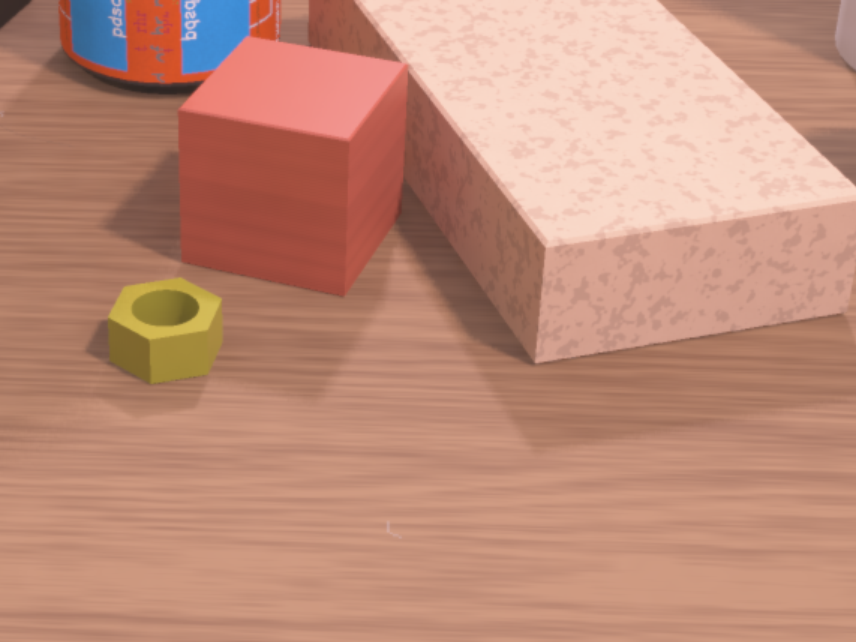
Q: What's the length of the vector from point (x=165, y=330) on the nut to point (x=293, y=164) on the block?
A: Looks like 4.3 cm.
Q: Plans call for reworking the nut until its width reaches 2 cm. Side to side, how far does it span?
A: 2.1 cm, roughly.
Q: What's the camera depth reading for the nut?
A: I'd estimate 38.3 cm.
